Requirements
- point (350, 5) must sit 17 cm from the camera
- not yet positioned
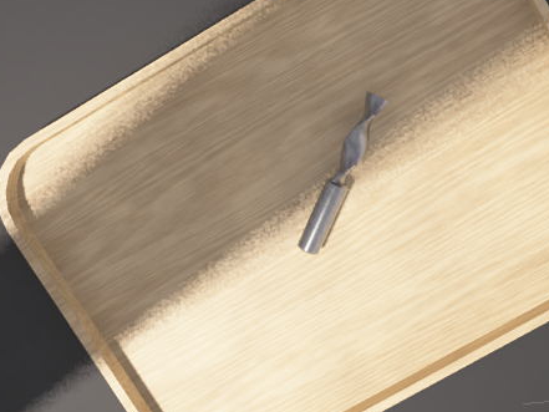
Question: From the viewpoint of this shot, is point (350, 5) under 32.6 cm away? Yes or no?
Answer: No

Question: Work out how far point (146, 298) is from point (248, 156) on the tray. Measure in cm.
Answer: 9.4

